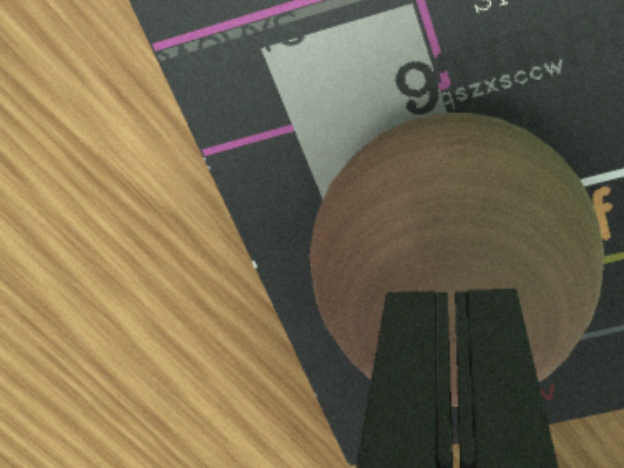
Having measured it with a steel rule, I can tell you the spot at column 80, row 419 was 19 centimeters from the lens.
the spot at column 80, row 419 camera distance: 19 centimeters.
